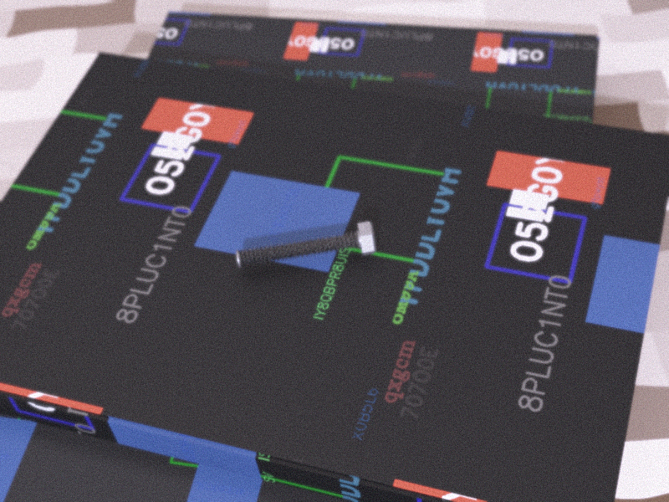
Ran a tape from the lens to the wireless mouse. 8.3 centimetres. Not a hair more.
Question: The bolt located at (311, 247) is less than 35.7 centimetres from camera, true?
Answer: yep

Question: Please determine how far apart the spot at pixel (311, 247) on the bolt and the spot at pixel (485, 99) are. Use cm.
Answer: 8.7 centimetres

